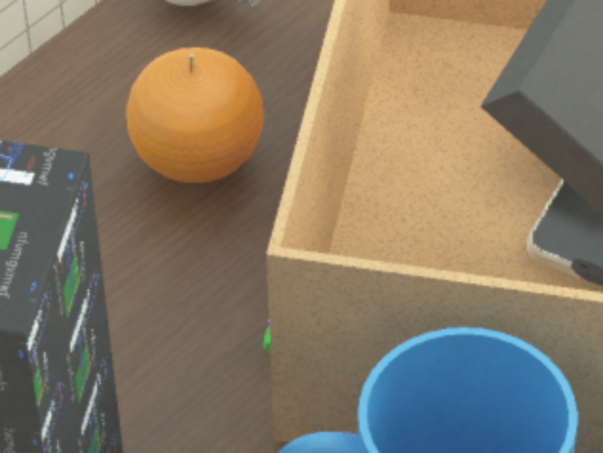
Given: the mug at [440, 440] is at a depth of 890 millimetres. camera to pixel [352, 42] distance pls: about 977 millimetres
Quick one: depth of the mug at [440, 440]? 890 millimetres
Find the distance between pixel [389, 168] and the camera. about 1025 millimetres
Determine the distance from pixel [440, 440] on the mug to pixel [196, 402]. about 109 millimetres
